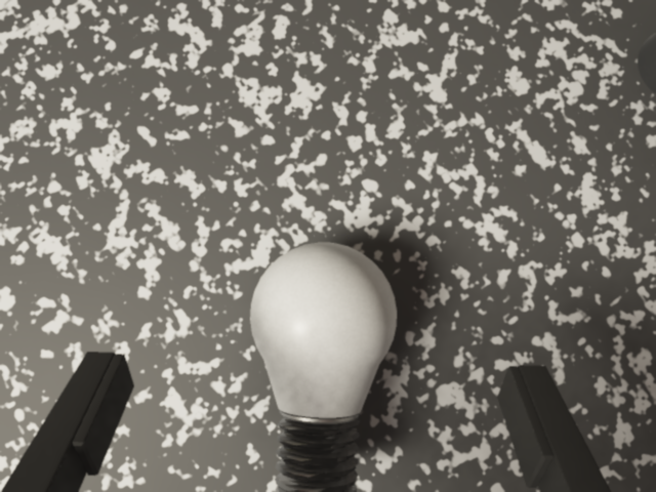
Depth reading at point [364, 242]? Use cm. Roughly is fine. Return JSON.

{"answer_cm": 18}

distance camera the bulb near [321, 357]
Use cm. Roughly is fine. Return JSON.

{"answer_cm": 13}

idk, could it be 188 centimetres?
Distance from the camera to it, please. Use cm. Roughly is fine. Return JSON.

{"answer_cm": 13}

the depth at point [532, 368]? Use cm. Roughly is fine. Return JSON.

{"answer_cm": 11}

